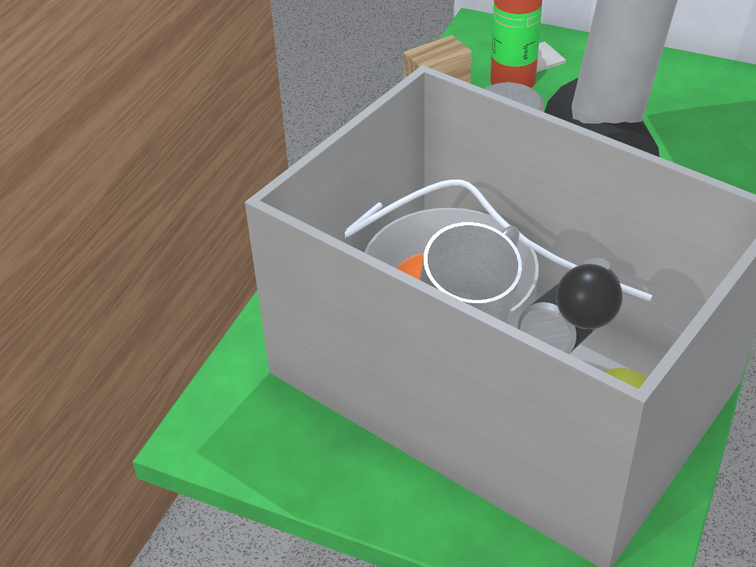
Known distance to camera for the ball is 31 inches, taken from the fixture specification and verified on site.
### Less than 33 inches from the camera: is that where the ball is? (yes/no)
Yes

